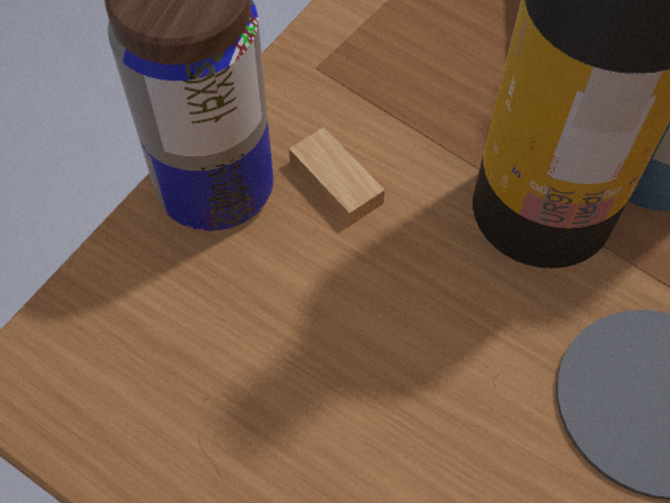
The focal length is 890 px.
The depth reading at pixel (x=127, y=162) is 159.8 cm.
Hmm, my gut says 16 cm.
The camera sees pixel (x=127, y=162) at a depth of 159.8 cm.
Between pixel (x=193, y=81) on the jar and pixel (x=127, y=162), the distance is 126.8 cm.
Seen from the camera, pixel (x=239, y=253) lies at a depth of 47.3 cm.
